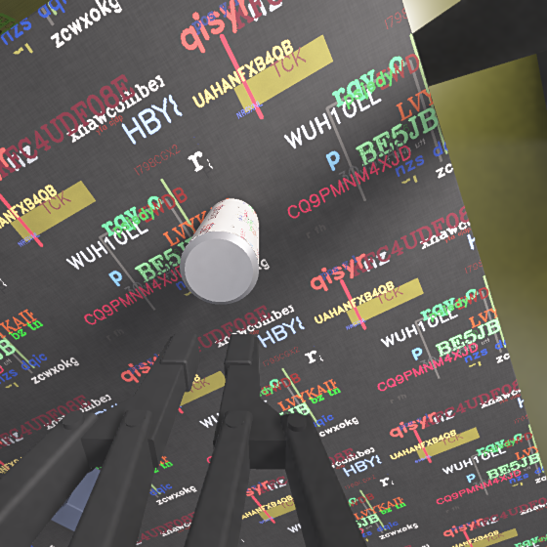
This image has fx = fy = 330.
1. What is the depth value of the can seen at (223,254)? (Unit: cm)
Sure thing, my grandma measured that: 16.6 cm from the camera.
16.6 cm
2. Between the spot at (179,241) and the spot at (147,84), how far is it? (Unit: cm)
11.1 cm
